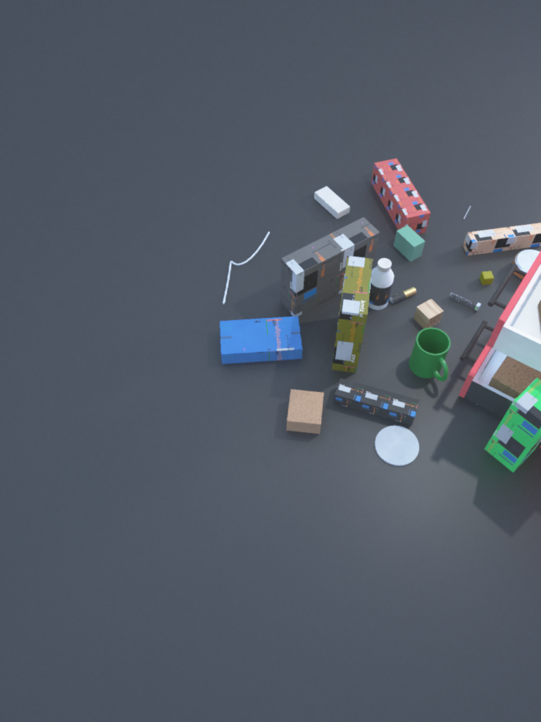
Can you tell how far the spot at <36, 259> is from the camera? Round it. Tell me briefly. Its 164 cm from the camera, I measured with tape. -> It's 164 cm away.
